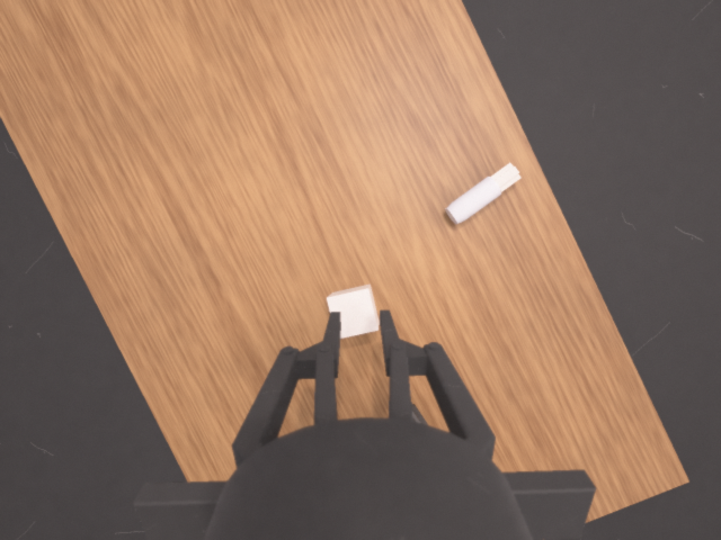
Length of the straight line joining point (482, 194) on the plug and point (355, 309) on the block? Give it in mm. Approx. 106 millimeters.
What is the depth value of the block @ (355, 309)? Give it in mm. Approx. 221 millimeters.
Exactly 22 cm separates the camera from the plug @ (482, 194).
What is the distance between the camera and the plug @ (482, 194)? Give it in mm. 220 millimeters.
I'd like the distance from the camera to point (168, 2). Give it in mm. Approx. 239 millimeters.
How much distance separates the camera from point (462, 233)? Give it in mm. Approx. 235 millimeters.
